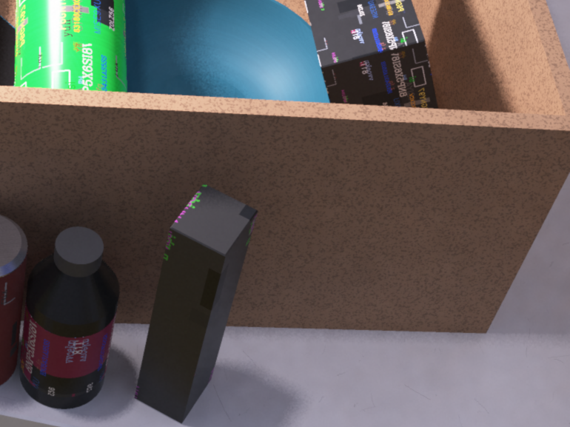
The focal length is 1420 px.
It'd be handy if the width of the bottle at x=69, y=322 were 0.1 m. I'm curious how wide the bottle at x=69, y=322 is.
0.058 m
